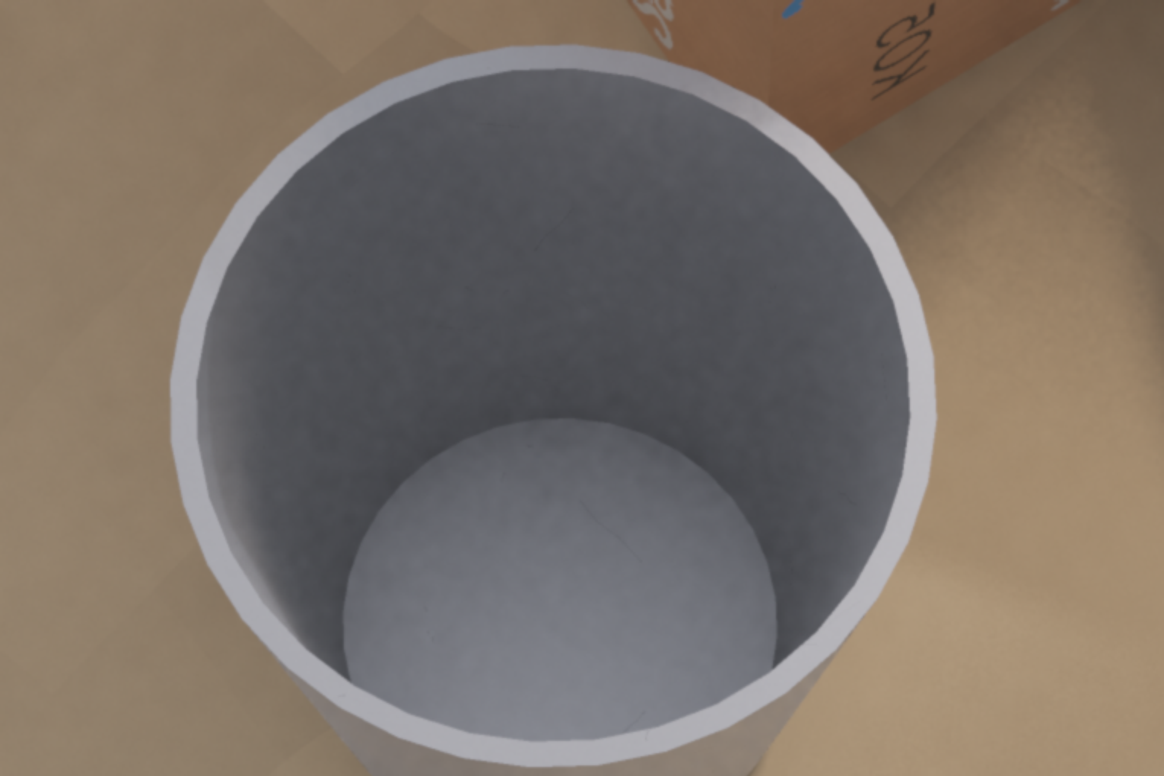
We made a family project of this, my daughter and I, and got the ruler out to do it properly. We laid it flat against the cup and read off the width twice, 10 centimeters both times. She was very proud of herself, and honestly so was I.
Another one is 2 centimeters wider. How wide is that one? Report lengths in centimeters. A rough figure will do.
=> 12
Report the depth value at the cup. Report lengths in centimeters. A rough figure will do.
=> 90
